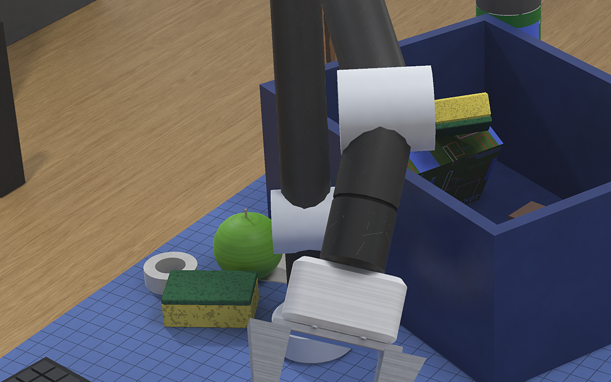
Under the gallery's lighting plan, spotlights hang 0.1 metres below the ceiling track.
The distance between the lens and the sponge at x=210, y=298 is 1.8 metres.
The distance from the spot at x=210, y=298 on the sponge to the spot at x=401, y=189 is 0.6 metres.
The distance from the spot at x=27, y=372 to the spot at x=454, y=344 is 0.4 metres.
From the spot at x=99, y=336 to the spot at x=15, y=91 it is 2.3 metres.
